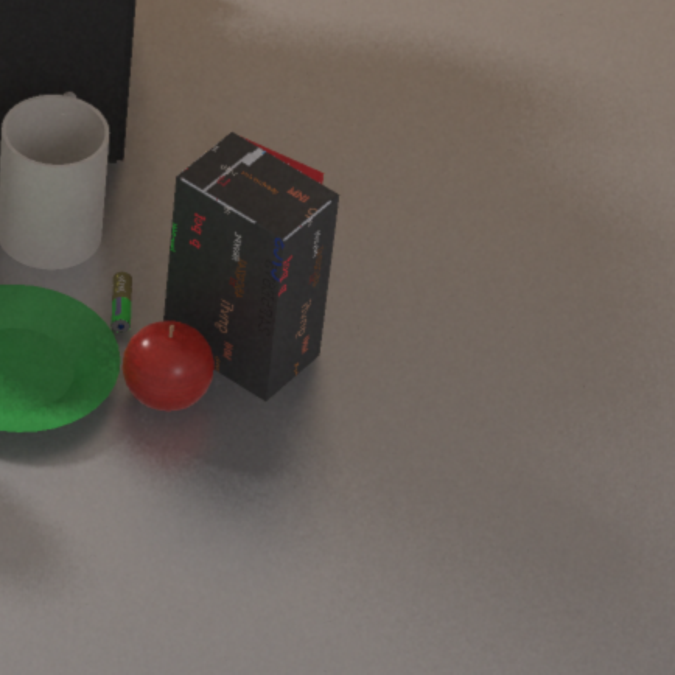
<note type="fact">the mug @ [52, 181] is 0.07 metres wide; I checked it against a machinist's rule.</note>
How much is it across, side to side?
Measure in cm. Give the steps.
Physical size: about 7.0 cm (as stated)
There's nothing to calculate: the width is 7.0 cm.
